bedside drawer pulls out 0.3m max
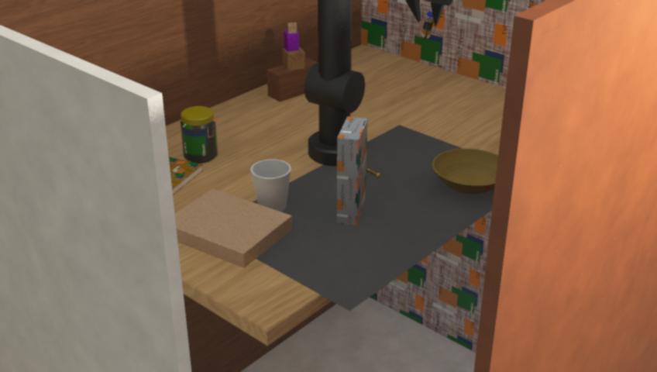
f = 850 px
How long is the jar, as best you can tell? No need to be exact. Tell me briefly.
Around 0.1m, longest side.
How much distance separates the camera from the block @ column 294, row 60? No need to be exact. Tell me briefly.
2m, roughly.
